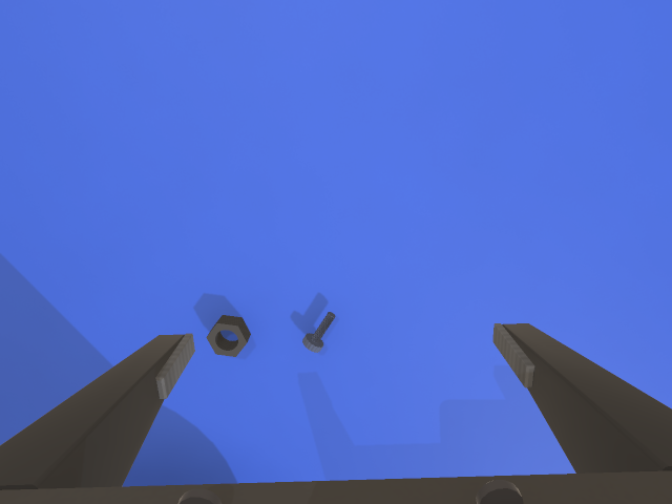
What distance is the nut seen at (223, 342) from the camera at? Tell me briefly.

The nut seen at (223, 342) sits about 206 mm away.

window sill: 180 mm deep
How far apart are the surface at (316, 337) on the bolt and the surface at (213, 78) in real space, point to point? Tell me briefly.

~116 mm

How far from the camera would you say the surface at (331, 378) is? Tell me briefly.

214 mm or so.

